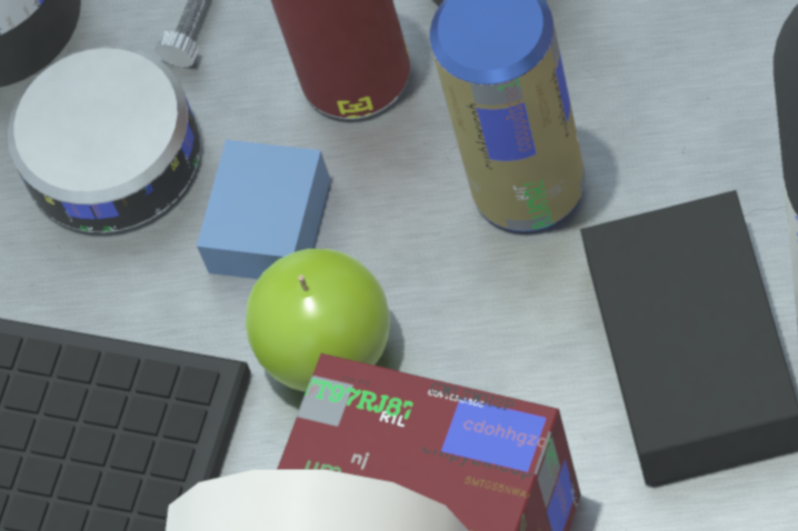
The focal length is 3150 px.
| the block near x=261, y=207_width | 0.05 m |
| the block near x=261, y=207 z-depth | 1.43 m |
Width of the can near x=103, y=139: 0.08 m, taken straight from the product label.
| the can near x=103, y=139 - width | 0.08 m |
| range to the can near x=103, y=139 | 1.39 m |
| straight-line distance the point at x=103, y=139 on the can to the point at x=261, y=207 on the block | 0.08 m |
